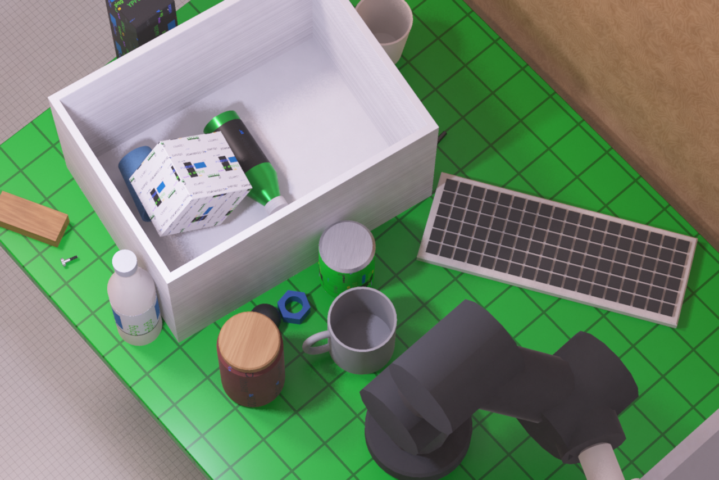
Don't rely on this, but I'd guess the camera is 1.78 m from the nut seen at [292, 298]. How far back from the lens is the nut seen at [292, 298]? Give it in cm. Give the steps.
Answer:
Physical size ~ 4.3 cm
Edge pixels: (277, 305), (310, 309)
Size in pixels = sqrt((310 - 277)**2 + (309 - 305)**2) = 33 px
Focal length ~ 2190 px
Depth = focal length * physical size / size in pixels = 2190 * 4.3 / 33 = 285.4 cm
